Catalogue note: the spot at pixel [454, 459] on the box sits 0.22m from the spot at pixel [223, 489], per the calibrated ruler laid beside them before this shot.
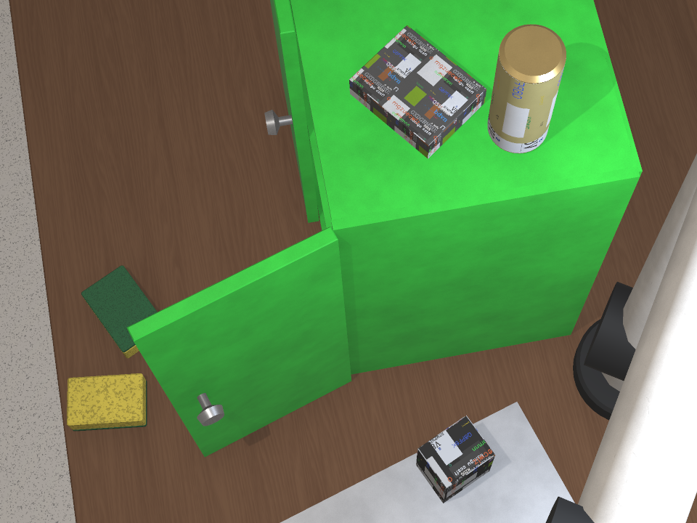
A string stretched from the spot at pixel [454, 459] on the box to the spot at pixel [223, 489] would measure 0.22m.
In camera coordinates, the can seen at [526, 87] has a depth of 0.806m.
